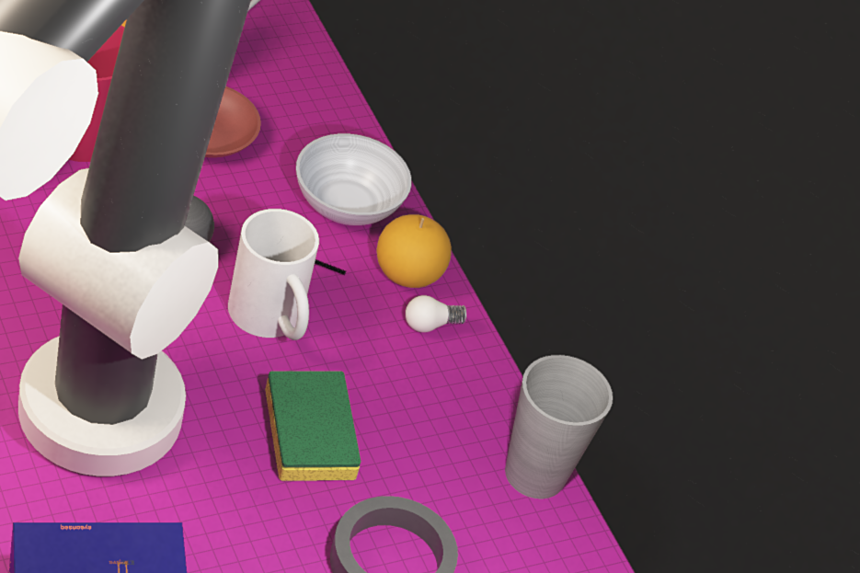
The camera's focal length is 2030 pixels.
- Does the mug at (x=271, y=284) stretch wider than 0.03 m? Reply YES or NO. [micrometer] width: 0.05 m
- YES
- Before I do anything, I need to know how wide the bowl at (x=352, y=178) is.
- 0.08 m
